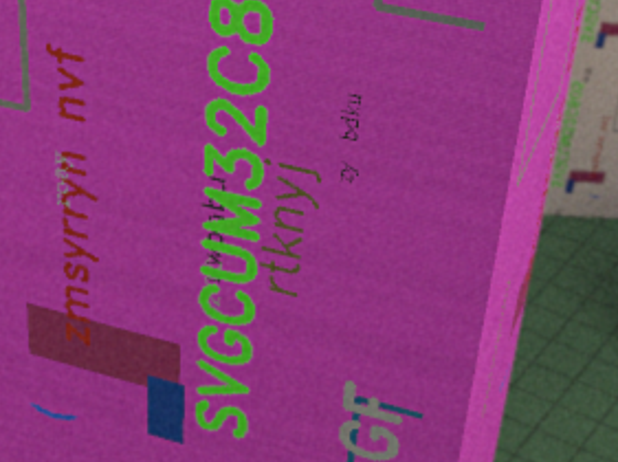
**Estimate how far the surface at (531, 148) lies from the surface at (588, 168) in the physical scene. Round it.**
0.4 m

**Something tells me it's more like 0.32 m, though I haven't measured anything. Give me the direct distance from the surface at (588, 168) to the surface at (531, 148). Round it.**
0.4 m

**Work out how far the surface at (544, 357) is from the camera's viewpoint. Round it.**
0.56 m

